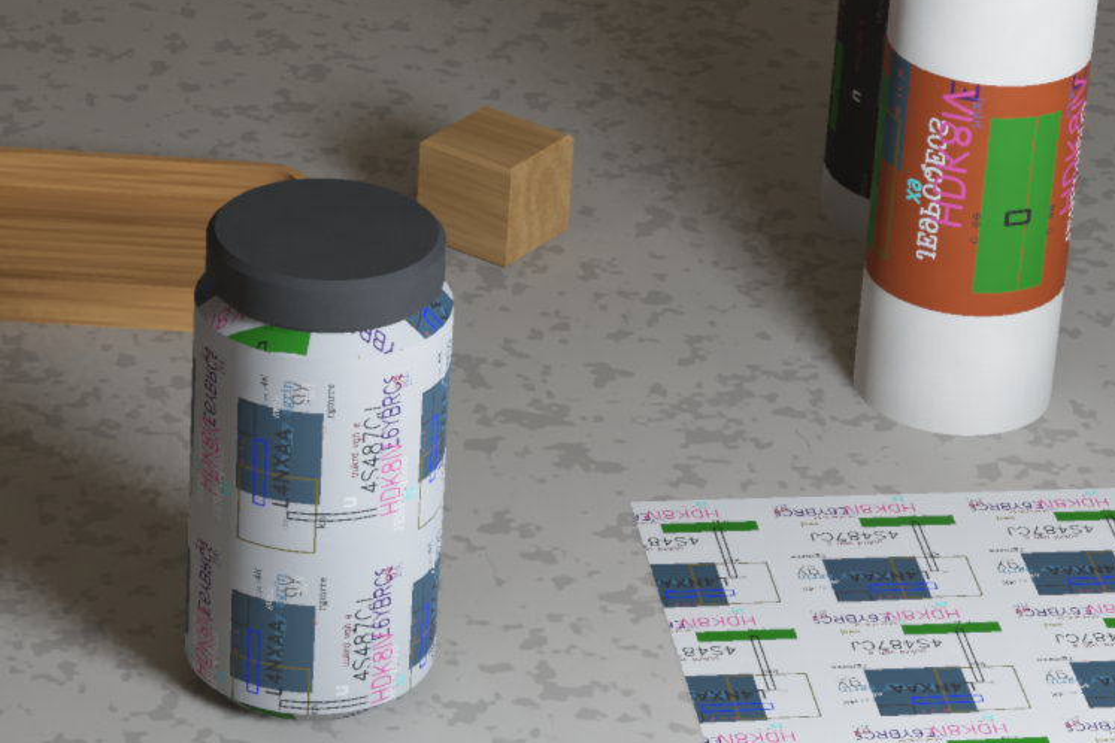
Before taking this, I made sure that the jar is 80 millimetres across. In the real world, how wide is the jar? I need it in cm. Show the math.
Actual span = 8.0 cm (given)
Answer: 8.0 cm
